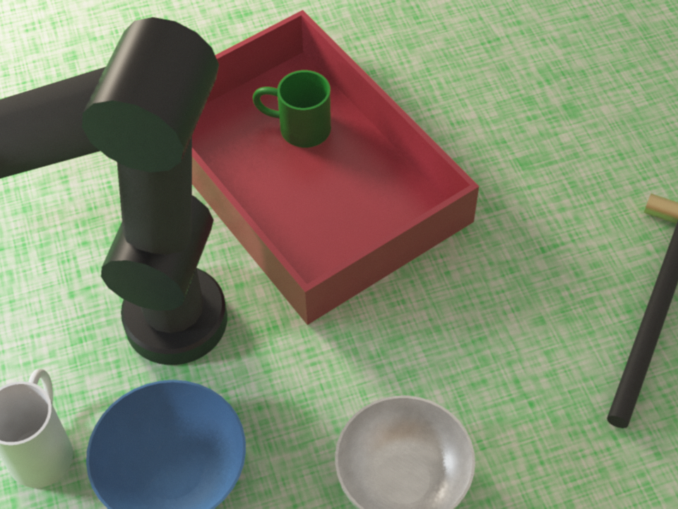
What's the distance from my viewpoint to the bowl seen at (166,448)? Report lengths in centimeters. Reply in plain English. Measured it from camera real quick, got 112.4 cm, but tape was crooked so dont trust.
In camera coordinates, the bowl seen at (166,448) has a depth of 129.7 cm.
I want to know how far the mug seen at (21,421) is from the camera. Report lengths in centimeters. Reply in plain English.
The mug seen at (21,421) sits 128.7 cm from the camera.
